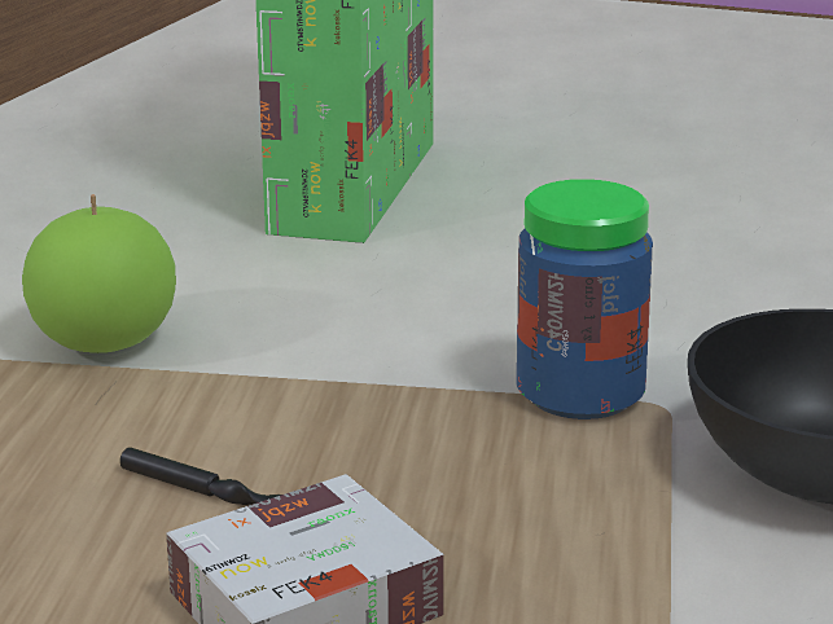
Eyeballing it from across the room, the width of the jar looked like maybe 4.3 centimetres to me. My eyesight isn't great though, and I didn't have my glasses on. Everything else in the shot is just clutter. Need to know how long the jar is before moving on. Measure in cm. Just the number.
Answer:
11
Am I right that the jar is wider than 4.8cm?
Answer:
yep
